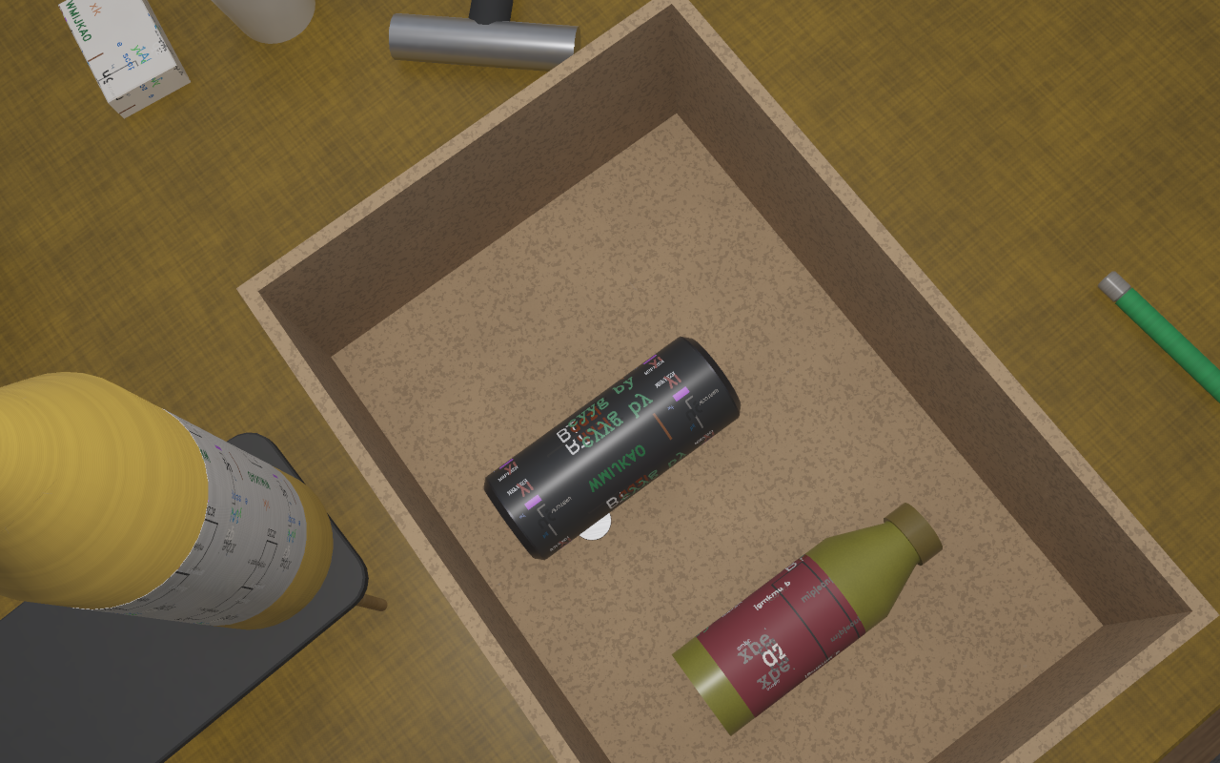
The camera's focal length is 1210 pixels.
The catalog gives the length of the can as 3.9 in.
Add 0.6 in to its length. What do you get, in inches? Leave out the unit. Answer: 4.5
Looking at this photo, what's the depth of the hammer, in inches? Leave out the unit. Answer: 20.7
